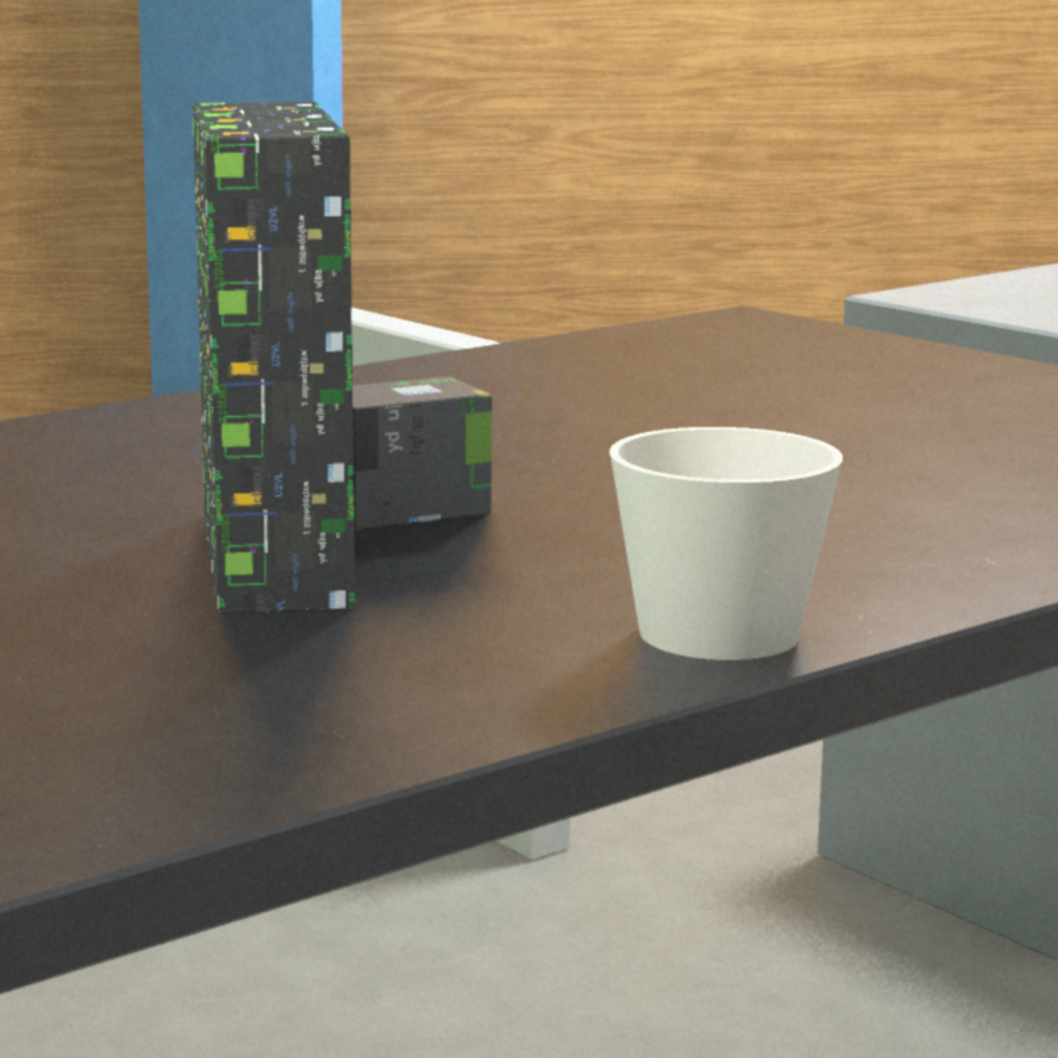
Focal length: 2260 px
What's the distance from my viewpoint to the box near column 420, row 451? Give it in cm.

Roughly 108.7 cm.

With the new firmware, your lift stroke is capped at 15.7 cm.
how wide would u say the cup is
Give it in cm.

Roughly 7.6 cm.

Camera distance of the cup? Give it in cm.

Roughly 87.2 cm.

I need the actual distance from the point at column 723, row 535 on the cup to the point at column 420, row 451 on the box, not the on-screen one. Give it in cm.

Roughly 24.4 cm.

